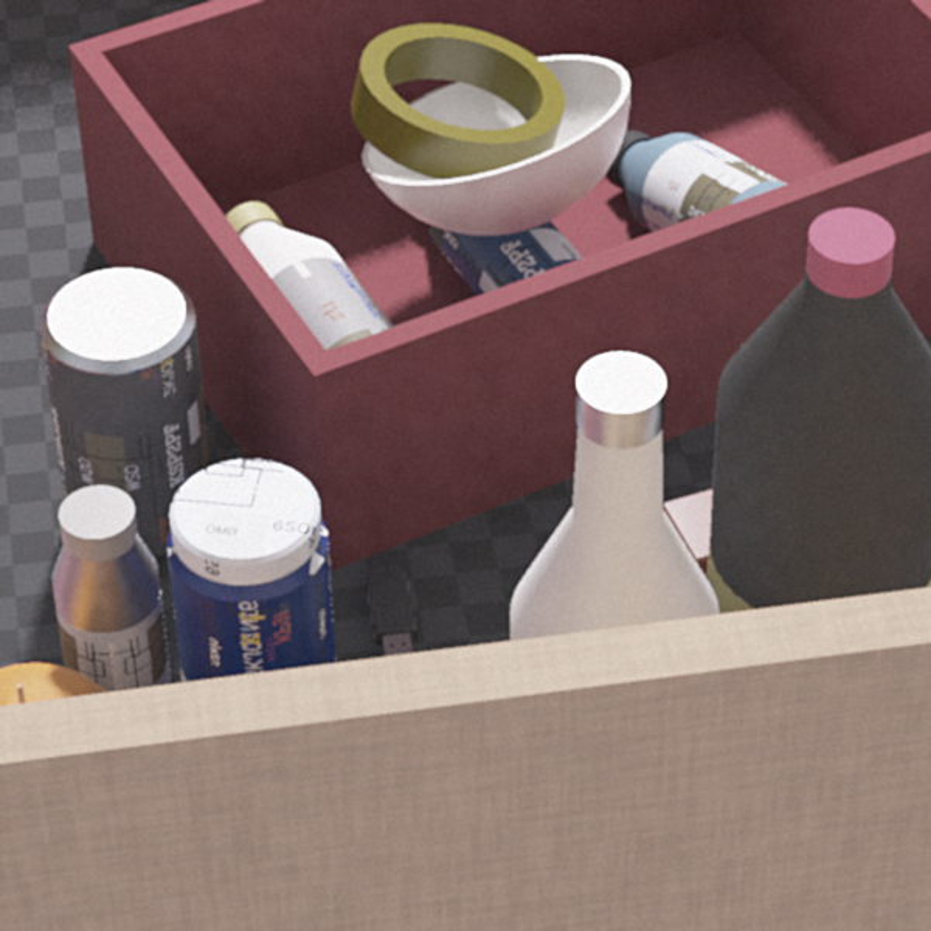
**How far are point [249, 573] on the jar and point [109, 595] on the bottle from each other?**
0.08 metres

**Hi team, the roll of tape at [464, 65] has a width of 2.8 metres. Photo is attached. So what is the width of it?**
Roughly 0.1 metres. The 2.8 metres figure must have the wrong number or unit.

